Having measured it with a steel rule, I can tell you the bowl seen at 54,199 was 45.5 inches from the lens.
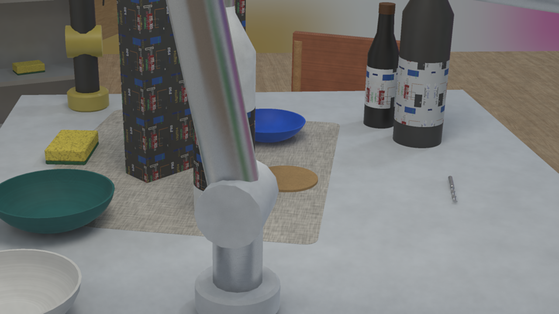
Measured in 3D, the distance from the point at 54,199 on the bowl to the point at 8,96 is 82.2 inches.
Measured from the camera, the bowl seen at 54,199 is 45.5 inches away.
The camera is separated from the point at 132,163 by 49.4 inches.
